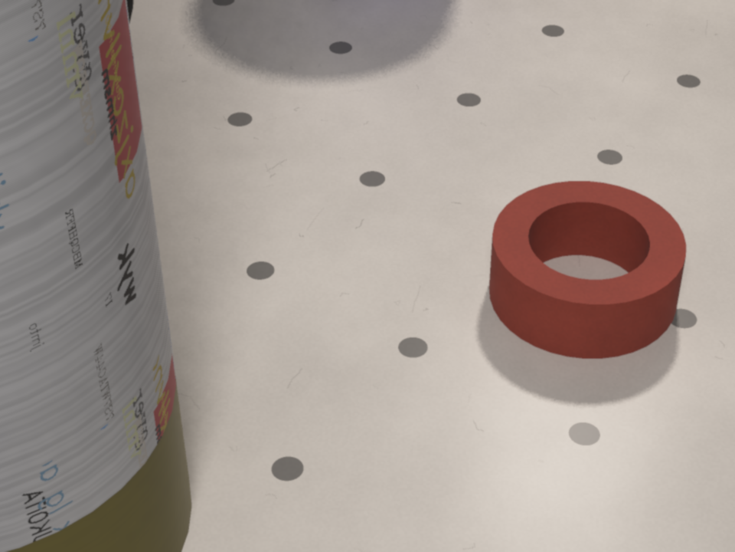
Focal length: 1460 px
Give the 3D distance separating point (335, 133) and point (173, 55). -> Straight line: 70 millimetres.
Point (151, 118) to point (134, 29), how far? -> roughly 54 millimetres
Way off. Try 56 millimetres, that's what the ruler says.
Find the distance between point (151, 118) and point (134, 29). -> I'll go with the given 56 millimetres.
